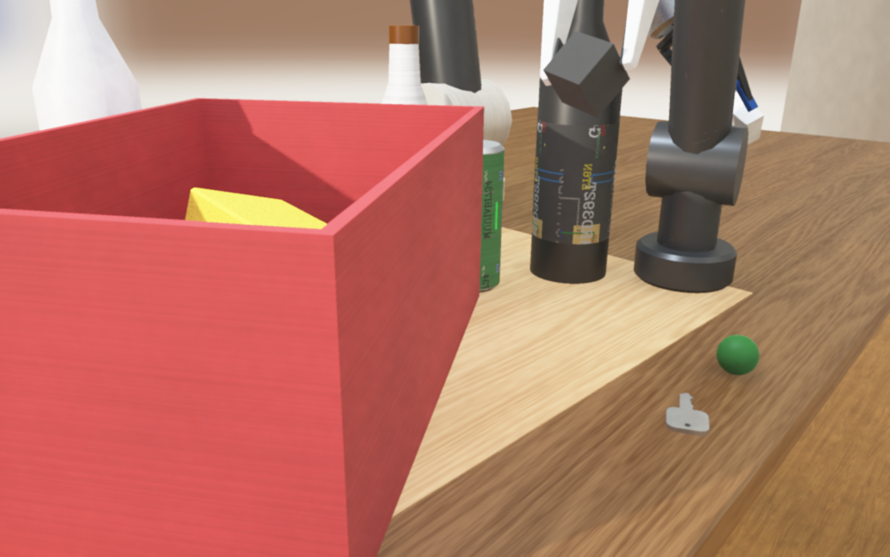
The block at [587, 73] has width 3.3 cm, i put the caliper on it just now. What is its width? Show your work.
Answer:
Actual size ≈ 3.3 cm, as given
Answer: 3.3 cm
